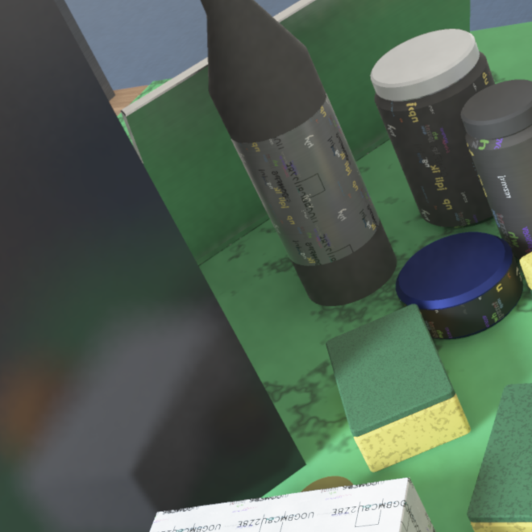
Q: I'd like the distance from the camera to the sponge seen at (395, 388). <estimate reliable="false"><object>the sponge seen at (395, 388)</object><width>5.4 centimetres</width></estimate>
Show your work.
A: True size ≈ 6.7 cm
Edges: (344, 409), (443, 367)
Apparent size = √((443 − 344)² + (409 − 367)²) = 108 px
Focal length ≈ 1140 px
Depth = focal length × true size / apparent size = 1140 × 6.7 / 108 = 70.7 cm
